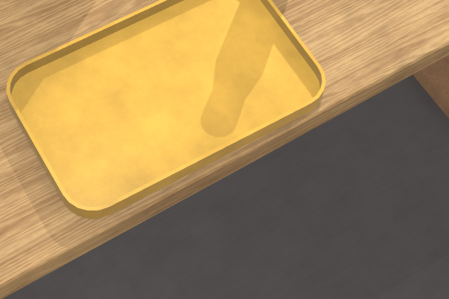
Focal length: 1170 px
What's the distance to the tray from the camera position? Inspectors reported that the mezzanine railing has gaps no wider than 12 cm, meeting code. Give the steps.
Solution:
Physical span ≈ 28.5 cm
Edge pixels: (36, 154), (289, 24)
Span in the image = √((289 − 36)² + (154 − 24)²) = 284 px
Depth = focal length × physical span / span in the image = 1170 × 28.5 / 284 = 117.4 cm
